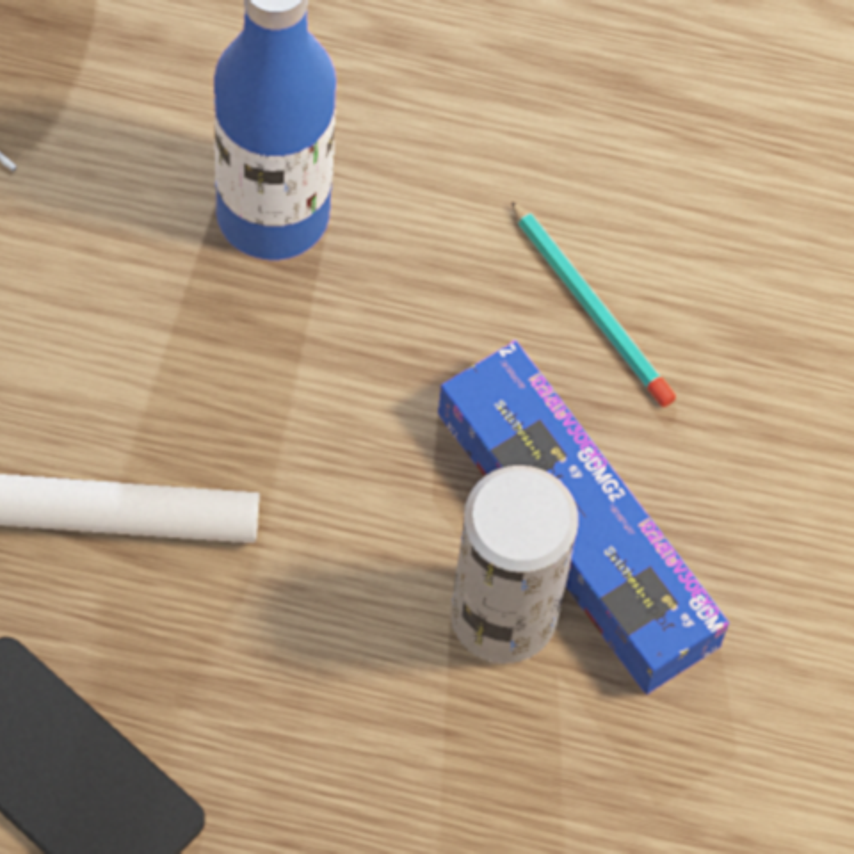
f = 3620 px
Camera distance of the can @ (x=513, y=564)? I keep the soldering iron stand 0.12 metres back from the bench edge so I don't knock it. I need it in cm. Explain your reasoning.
Physical size ≈ 5.1 cm
Opposite edges: (459, 554), (565, 575)
Size in pixels = sqrt((565 - 459)^2 + (575 - 554)^2) = 108 px
Depth = focal length * physical size / size in pixels = 3620 * 5.1 / 108 = 170.9 cm
